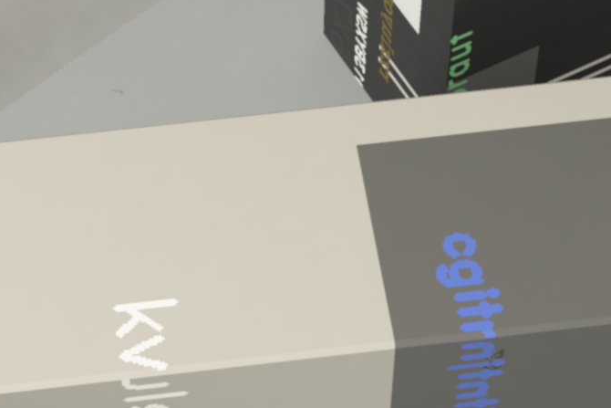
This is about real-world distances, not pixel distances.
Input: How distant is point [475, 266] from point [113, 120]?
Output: 85 millimeters.
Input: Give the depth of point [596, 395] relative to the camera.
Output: 361 millimeters.
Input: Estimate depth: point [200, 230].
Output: 353 millimeters.
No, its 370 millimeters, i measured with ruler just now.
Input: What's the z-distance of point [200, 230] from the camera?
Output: 370 millimeters.
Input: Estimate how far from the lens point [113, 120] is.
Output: 430 millimeters.
